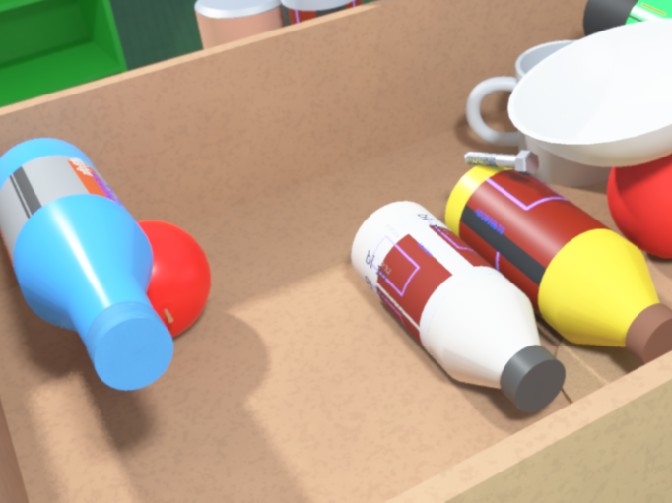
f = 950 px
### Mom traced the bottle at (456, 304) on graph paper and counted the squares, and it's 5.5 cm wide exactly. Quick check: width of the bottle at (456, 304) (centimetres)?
5.5 cm

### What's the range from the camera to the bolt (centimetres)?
56.2 cm

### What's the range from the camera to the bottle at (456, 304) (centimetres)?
49.2 cm

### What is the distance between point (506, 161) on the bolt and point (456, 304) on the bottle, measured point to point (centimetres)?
10.6 cm

